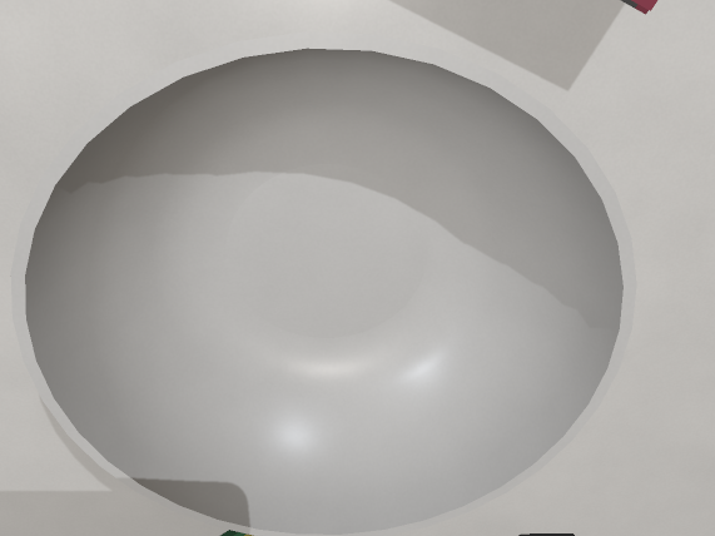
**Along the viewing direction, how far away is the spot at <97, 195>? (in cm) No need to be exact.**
16cm

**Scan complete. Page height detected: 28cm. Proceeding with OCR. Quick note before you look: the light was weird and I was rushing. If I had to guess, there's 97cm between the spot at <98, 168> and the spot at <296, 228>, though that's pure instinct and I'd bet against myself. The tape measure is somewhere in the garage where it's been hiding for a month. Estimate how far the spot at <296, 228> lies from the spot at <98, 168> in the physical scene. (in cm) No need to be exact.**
6cm

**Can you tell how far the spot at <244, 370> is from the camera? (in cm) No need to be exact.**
22cm

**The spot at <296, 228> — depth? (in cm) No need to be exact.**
20cm

